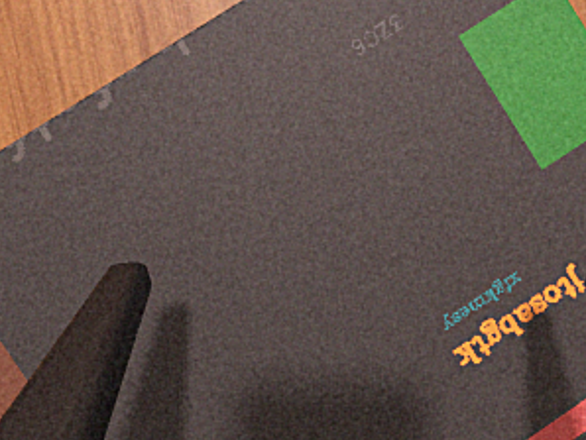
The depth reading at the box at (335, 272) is 16.7 cm.
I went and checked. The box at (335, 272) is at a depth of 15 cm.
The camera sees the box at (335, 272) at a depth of 15 cm.
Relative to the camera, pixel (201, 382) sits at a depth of 15.5 cm.
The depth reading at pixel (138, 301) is 10.8 cm.
